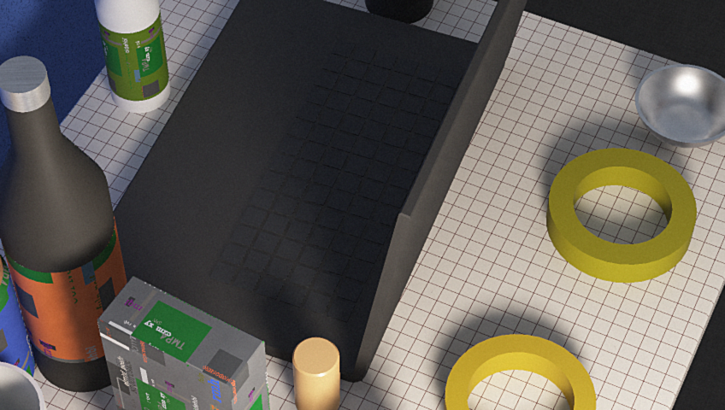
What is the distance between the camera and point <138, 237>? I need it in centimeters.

128 centimetres

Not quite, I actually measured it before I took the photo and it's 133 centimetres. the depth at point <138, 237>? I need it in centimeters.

133 centimetres

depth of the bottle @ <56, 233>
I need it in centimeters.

110 centimetres

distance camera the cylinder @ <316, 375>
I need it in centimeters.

119 centimetres

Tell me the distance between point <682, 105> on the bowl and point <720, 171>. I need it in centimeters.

7 centimetres

